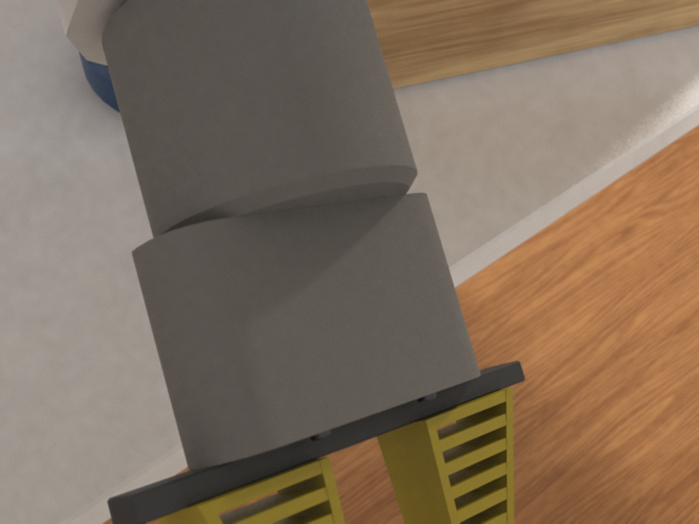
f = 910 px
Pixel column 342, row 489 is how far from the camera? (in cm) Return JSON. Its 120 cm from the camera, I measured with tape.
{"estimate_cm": 120}
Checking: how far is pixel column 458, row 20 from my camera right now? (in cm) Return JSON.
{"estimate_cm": 57.9}
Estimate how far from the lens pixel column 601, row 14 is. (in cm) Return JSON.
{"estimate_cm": 62}
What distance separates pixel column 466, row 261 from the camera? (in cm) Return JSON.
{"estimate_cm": 54.3}
